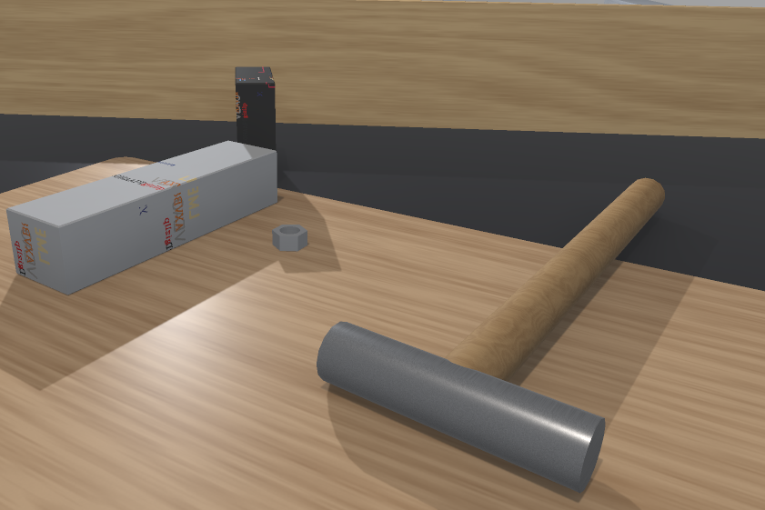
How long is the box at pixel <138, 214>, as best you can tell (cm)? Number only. 18.5
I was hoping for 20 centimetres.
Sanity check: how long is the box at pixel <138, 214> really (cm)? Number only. 18.5
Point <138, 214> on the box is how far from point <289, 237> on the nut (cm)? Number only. 9.1
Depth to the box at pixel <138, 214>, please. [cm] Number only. 40.5
